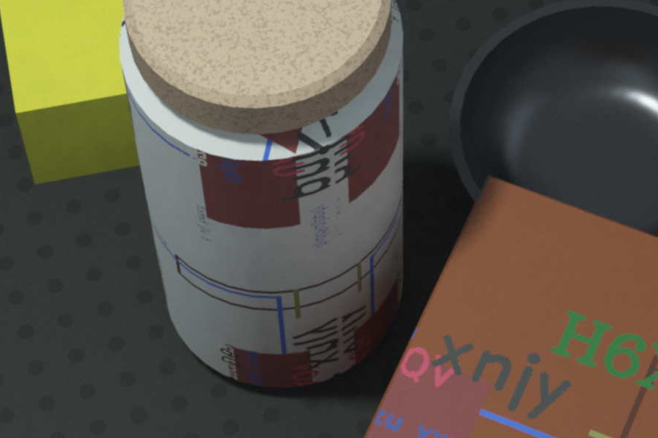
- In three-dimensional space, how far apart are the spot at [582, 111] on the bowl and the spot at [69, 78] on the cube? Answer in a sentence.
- Going straight from the spot at [582, 111] on the bowl to the spot at [69, 78] on the cube covers 145 millimeters.
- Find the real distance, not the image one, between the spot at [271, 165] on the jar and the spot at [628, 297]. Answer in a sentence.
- In the real scene, the spot at [271, 165] on the jar and the spot at [628, 297] are separated by 101 millimeters, point to point.
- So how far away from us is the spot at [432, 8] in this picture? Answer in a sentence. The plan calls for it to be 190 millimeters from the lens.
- The spot at [432, 8] has a depth from the camera of 699 millimeters.
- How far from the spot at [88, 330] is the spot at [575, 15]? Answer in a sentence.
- The distance from the spot at [575, 15] to the spot at [88, 330] is 161 millimeters.
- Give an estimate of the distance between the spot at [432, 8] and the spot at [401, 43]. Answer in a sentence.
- A string stretched from the spot at [432, 8] to the spot at [401, 43] would measure 158 millimeters.
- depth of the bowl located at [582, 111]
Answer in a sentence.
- The bowl located at [582, 111] sits 676 millimeters from the camera.
